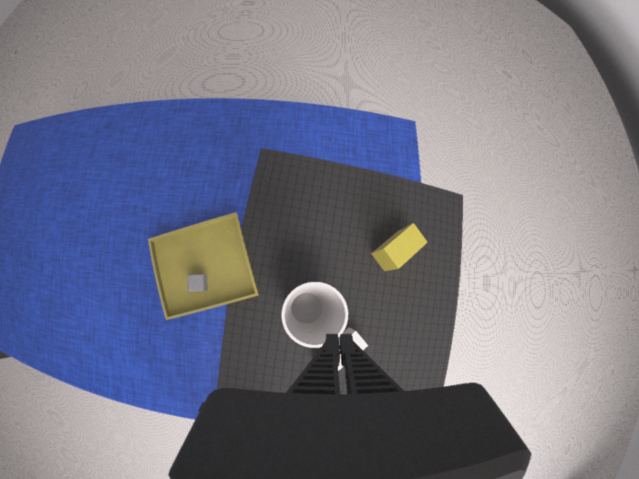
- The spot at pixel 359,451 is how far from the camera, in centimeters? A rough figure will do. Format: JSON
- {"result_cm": 5}
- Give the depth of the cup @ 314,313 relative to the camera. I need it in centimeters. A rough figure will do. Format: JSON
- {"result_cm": 40}
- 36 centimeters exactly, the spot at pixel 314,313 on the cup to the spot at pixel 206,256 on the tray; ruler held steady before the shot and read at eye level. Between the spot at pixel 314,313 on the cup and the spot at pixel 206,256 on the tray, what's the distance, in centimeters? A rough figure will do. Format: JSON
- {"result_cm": 36}
